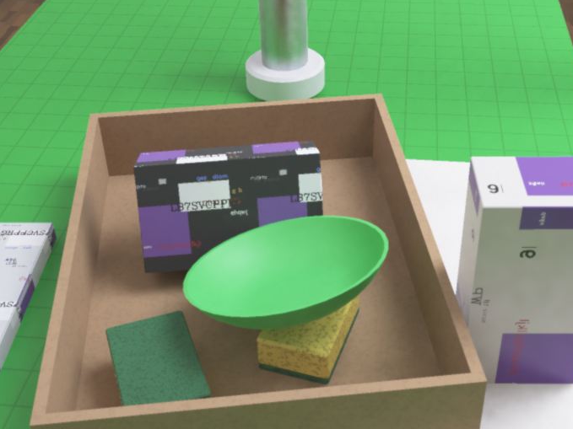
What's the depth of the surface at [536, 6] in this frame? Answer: 124.2 cm
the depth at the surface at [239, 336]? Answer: 71.6 cm
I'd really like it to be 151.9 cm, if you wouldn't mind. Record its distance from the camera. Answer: 71.6 cm
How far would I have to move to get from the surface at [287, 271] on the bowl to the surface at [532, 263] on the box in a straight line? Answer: 21.6 cm
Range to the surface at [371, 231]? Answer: 69.3 cm
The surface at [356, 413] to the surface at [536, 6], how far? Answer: 85.5 cm
